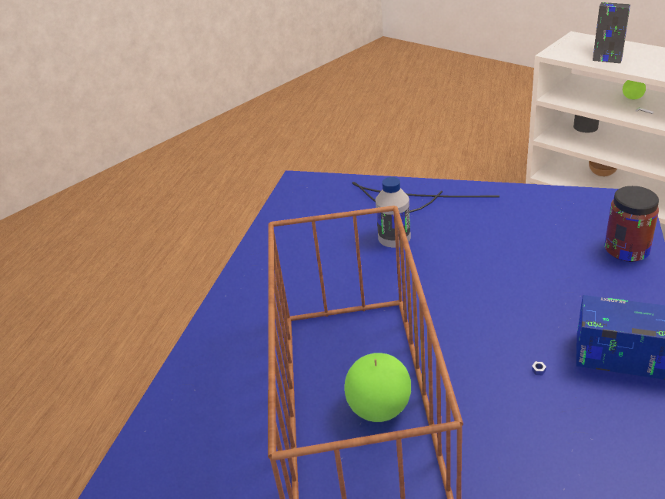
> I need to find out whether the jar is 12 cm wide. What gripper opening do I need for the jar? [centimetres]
~7 cm
